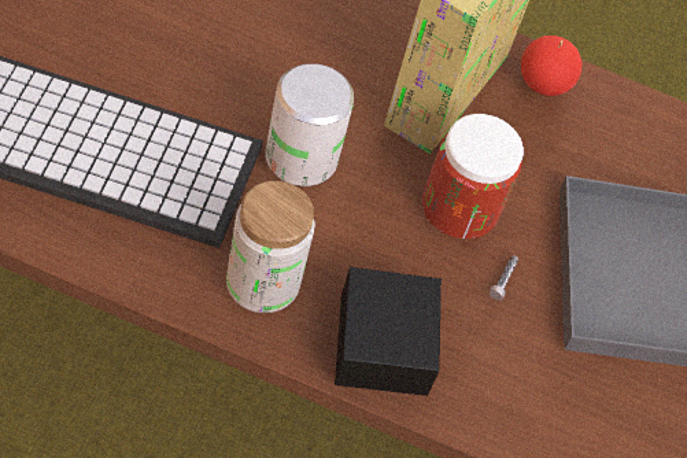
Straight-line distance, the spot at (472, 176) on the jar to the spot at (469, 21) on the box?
145 mm.
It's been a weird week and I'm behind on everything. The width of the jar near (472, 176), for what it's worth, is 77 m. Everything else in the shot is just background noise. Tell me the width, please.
77 m can't be right. It looks like about 77 mm.
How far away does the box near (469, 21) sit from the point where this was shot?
1169 mm.
